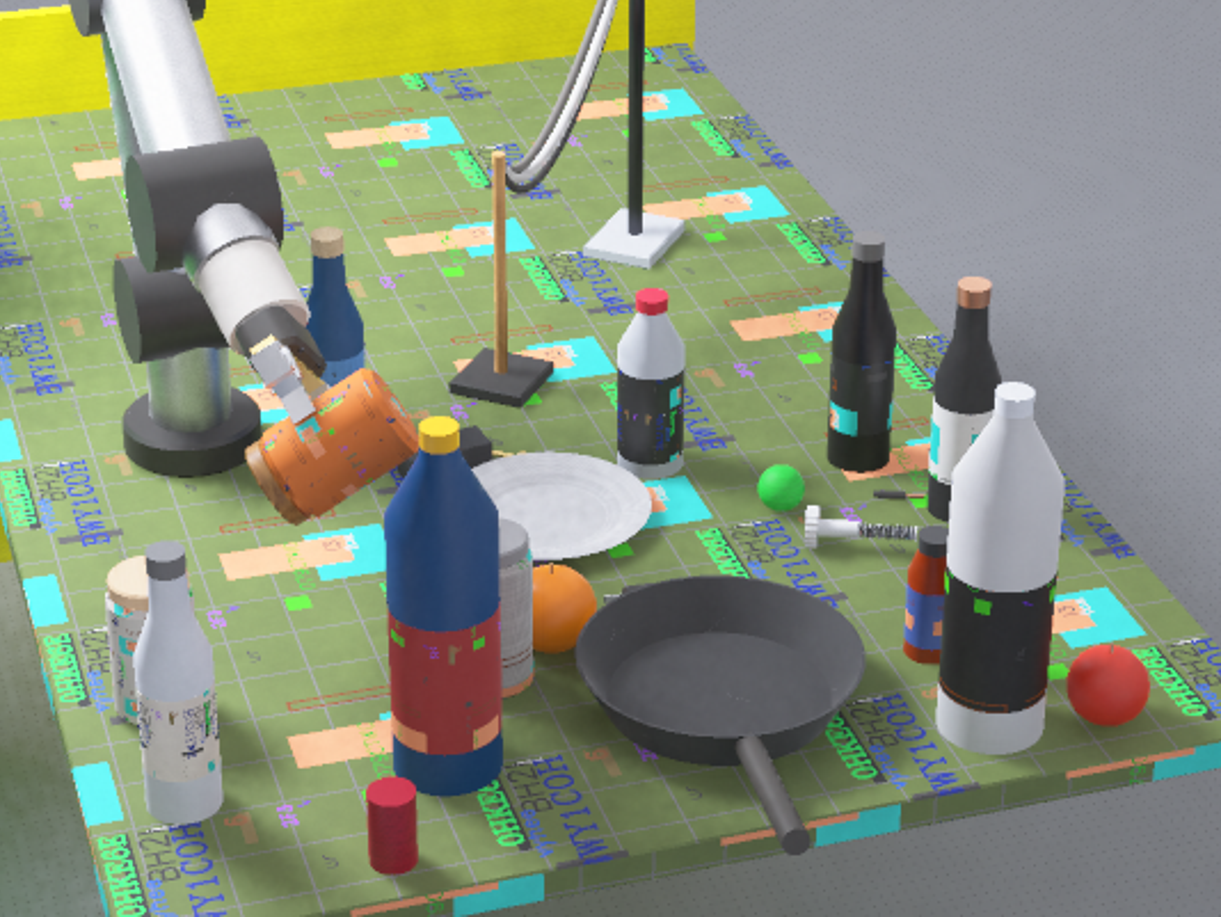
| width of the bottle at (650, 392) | 6 centimetres |
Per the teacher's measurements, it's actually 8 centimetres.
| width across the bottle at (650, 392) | 8 centimetres |
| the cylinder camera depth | 305 centimetres |
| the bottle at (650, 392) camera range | 373 centimetres |
